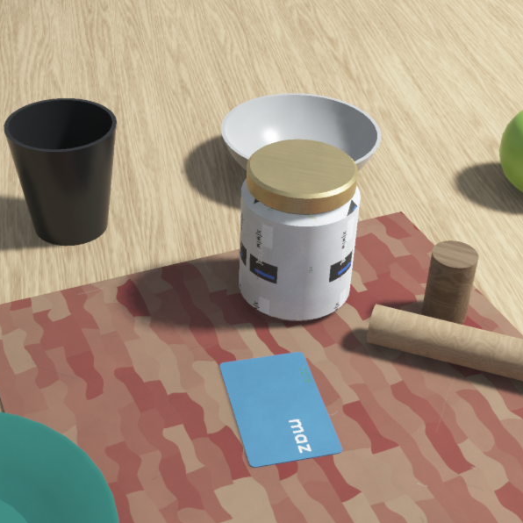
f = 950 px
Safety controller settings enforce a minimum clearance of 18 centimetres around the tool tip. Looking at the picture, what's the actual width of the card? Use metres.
The width across the card works out to 0.055 m.

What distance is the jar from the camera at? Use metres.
Along the camera's viewing axis, the jar is 0.574 m out.

